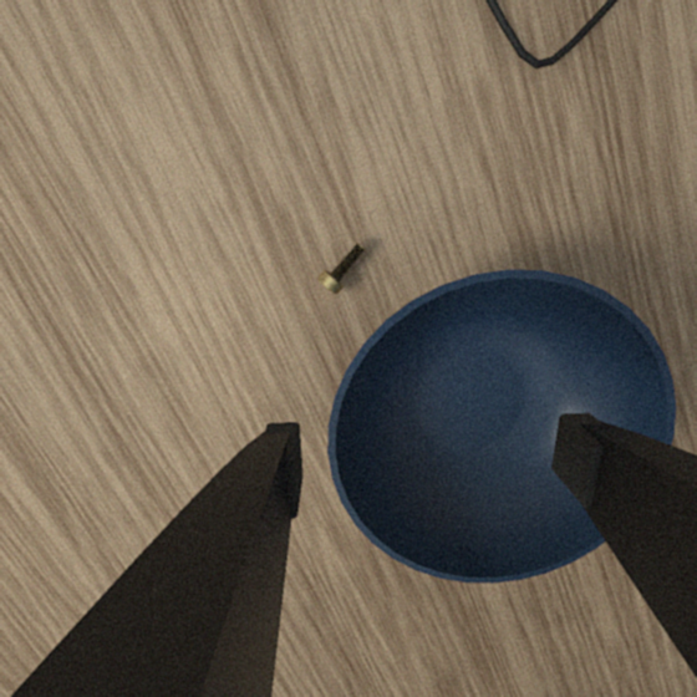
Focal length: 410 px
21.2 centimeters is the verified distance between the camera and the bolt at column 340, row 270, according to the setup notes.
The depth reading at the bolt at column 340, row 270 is 21.2 centimeters.
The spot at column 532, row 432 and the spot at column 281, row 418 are 14.7 centimeters apart.
